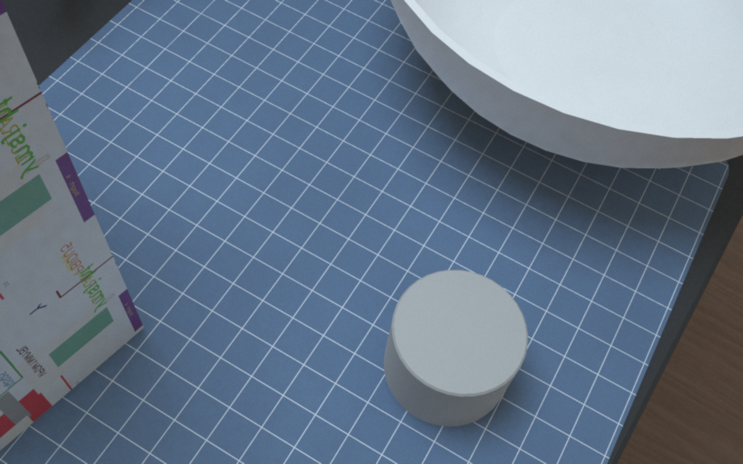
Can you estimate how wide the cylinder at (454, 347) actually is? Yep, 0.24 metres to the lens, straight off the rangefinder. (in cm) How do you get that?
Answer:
Distance from the camera = 24.0 cm (as stated)
Opposite edges: (394, 310), (509, 384)
Size in pixels = √((509 - 394)² + (384 - 310)²) = 137 px
Focal length ≈ 800 px
True size = distance from the camera × size in pixels / focal length = 24.0 × 137 / 800 = 4.1 cm
